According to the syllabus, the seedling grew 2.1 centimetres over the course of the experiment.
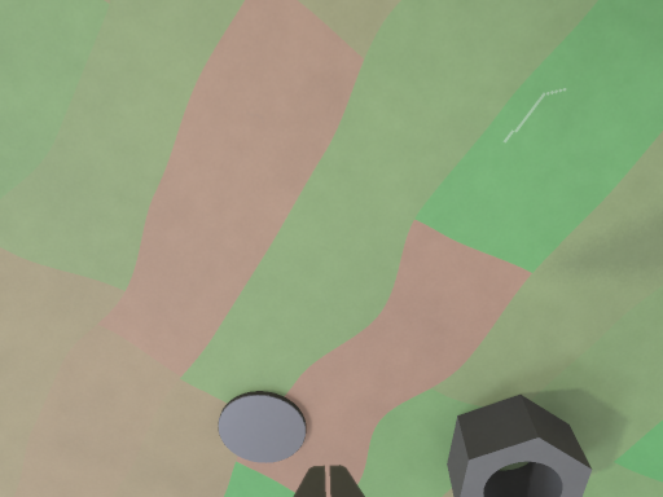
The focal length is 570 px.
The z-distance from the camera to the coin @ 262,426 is 16.3 centimetres.
